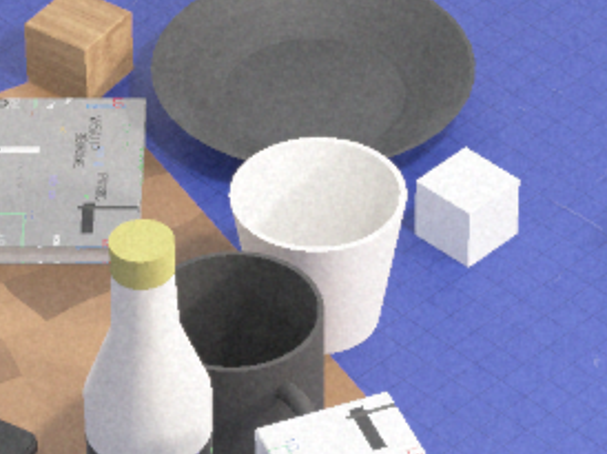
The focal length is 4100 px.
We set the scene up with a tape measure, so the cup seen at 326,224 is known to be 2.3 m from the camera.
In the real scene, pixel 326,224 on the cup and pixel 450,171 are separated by 0.08 m, point to point.
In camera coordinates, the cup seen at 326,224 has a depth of 2.3 m.
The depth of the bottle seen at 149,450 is 2.02 m.
